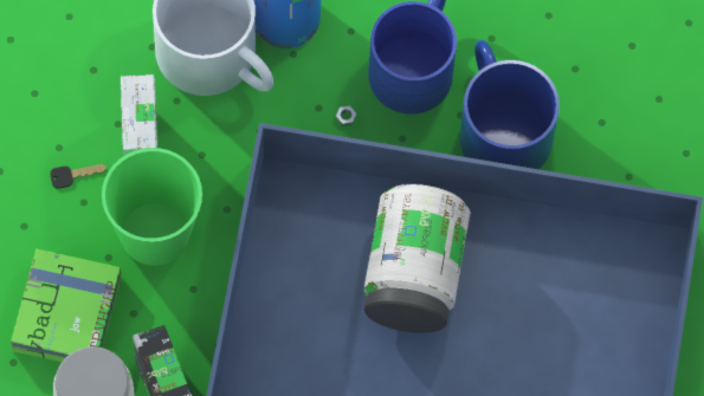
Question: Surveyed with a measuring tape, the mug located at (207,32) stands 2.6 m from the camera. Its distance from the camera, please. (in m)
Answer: 2.6 m.

